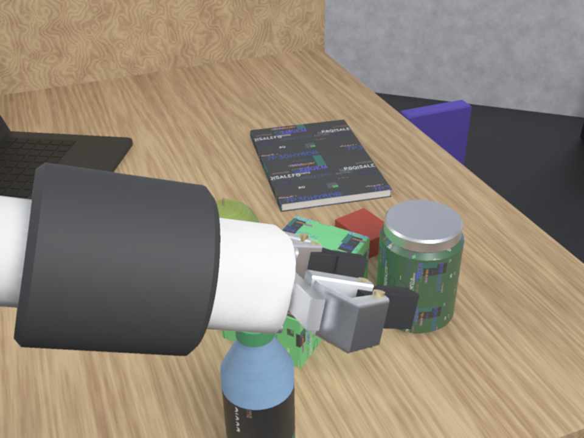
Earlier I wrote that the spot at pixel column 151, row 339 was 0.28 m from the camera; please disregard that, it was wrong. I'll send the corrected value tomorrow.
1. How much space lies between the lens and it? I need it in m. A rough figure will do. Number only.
0.26
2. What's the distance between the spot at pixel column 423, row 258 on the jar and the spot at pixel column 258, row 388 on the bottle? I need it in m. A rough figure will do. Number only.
0.24
